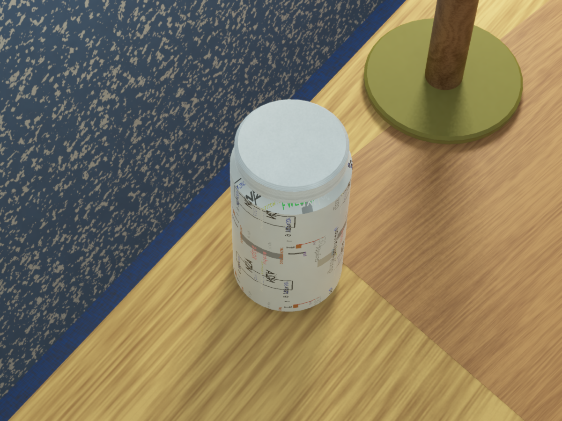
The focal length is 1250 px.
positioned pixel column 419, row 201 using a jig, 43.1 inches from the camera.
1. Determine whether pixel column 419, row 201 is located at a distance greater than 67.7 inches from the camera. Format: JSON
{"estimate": false}
